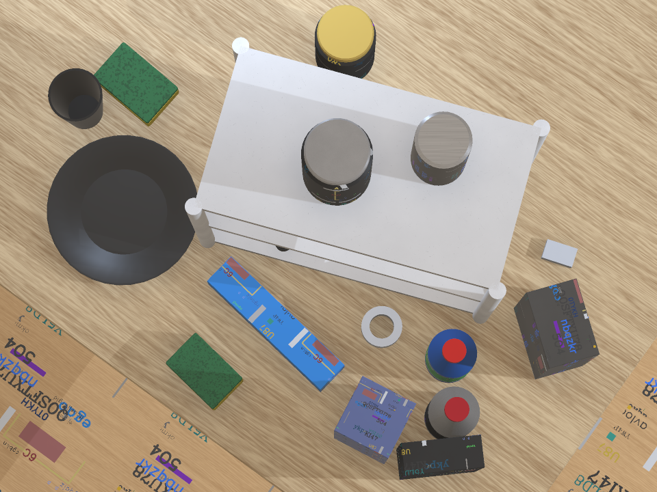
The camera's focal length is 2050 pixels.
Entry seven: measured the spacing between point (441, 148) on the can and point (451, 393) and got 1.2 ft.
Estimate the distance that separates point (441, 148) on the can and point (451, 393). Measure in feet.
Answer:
That's given as 1.2 ft.
